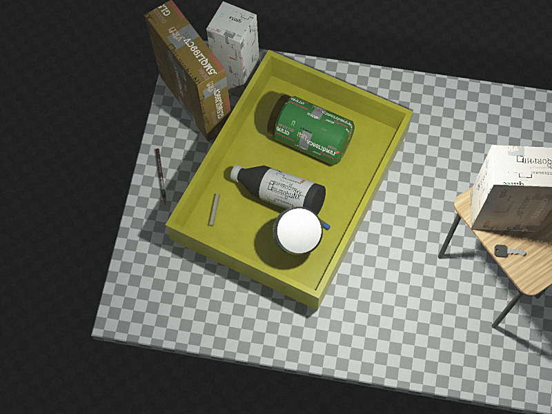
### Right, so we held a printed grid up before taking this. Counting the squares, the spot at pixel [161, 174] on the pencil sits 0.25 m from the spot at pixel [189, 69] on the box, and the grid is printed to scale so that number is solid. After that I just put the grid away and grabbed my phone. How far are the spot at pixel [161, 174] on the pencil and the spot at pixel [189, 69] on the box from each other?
0.25 m

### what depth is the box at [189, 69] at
1.58 m

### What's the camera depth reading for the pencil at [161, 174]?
1.74 m

